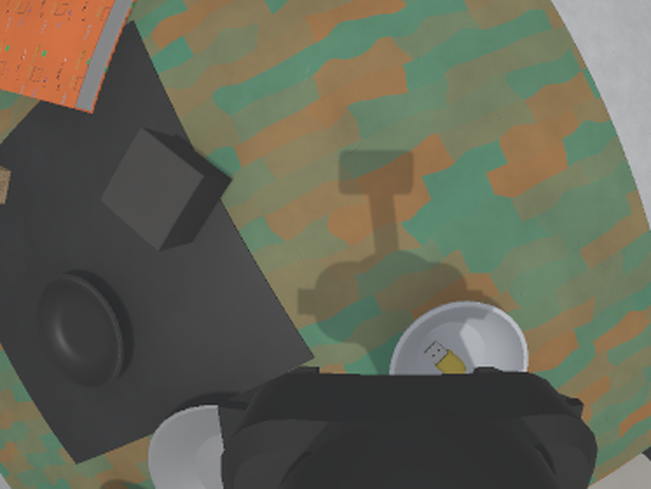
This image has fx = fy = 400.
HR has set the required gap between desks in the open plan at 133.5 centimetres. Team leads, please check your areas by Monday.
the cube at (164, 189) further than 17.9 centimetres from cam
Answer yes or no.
yes
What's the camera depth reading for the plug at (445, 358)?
The scene depth at the plug at (445, 358) is 25.9 centimetres.
